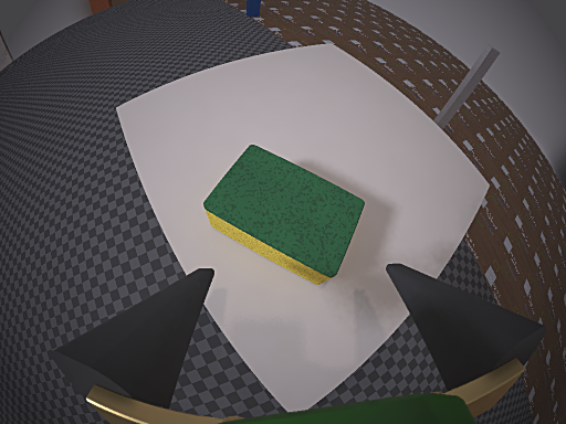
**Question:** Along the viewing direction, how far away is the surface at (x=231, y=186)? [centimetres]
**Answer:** 15.2 cm.

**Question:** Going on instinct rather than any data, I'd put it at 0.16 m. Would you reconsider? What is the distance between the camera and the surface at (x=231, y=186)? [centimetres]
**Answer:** 15.2 cm.

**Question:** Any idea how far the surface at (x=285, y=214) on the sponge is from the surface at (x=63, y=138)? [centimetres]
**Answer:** 29.9 cm.

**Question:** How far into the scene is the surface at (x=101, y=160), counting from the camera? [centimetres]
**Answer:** 19.1 cm.

